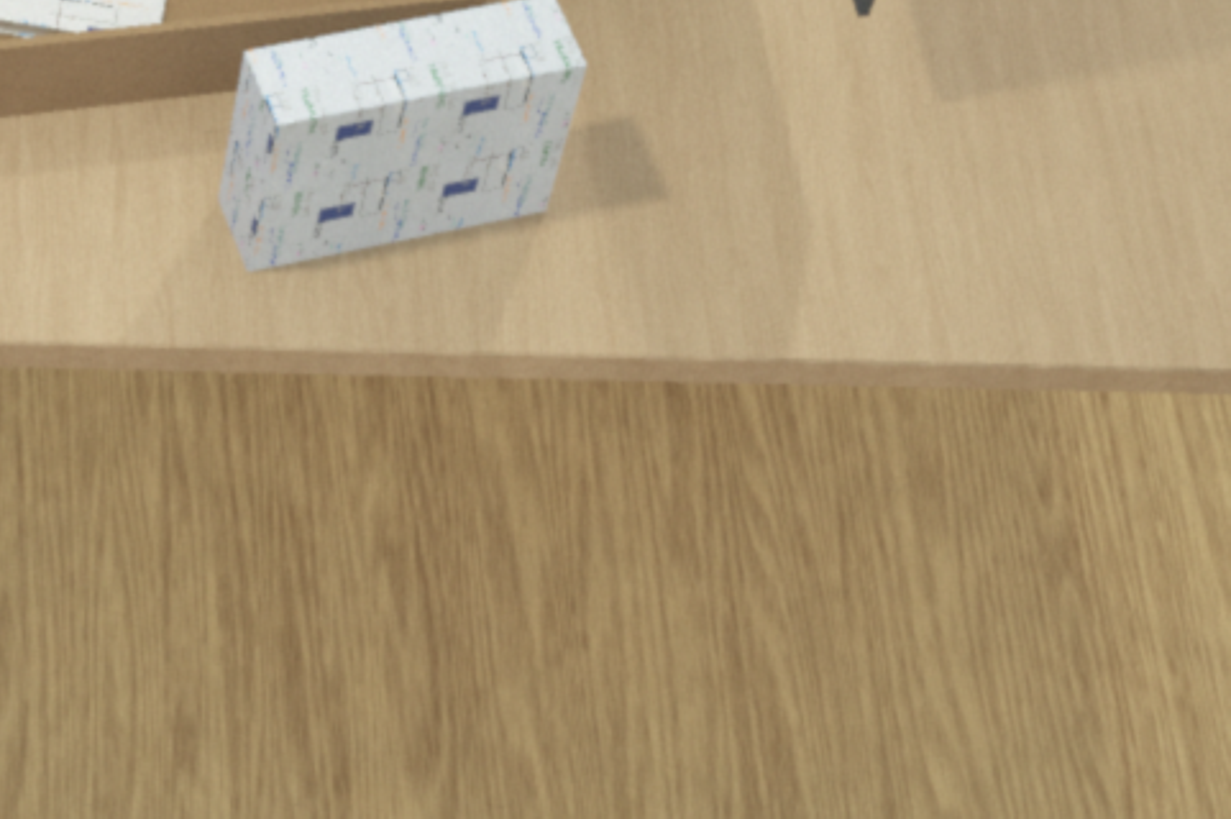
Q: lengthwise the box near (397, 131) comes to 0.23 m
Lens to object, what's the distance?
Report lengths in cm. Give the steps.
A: Actual span: about 23.0 cm (your figure)
Edges: (225, 165), (576, 95)
Apparent span = sqrt((576 - 225)^2 + (165 - 95)^2) = 358 px
Focal length: about 4160 px
Distance from the camera = focal length * actual span / apparent span = 4160 * 23.0 / 358 = 267.3 cm
